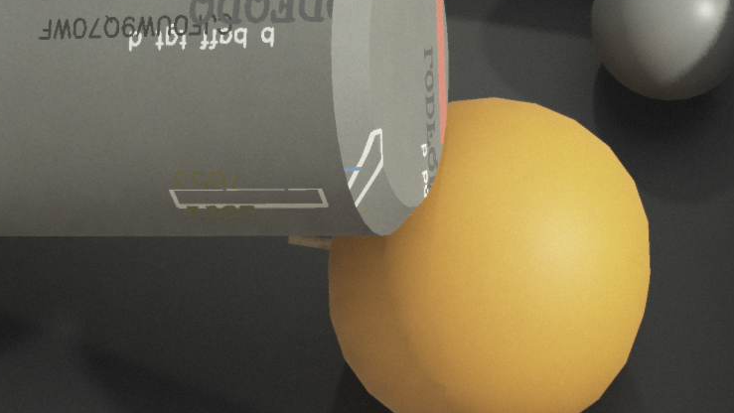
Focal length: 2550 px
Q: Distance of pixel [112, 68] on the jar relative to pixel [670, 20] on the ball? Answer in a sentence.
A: The segment joining pixel [670, 20] on the ball and pixel [112, 68] on the jar has a length of 16.7 centimetres.
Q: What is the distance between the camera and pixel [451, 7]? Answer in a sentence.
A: The camera is separated from pixel [451, 7] by 66.9 centimetres.
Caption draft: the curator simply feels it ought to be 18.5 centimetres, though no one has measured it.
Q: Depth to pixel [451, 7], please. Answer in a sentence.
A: The depth of pixel [451, 7] is 66.9 centimetres.
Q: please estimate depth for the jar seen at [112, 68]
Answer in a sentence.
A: The camera depth at the jar seen at [112, 68] is 51.8 centimetres.
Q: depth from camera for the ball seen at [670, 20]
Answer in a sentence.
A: The camera depth at the ball seen at [670, 20] is 62.6 centimetres.
